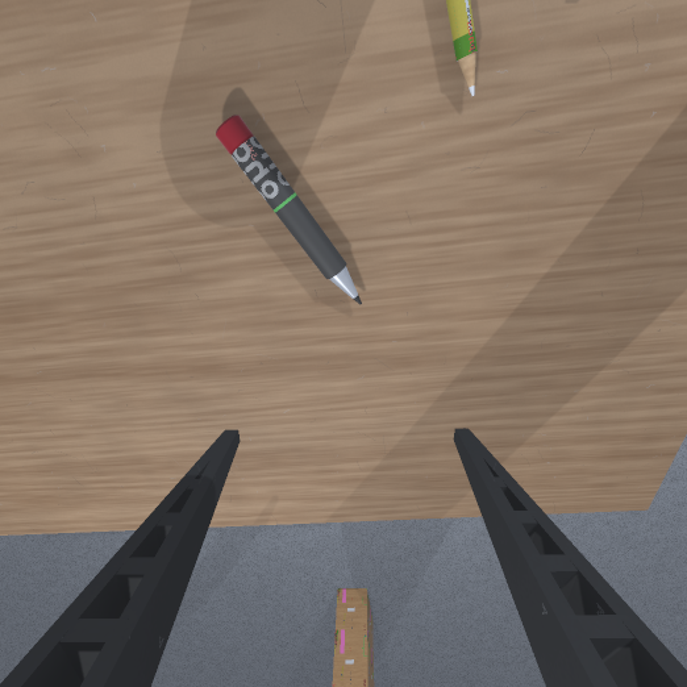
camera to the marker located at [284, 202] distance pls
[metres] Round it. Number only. 0.19
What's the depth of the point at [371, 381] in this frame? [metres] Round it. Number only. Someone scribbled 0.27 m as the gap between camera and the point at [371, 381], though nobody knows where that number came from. 0.26
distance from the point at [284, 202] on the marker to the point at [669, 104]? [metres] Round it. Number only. 0.19
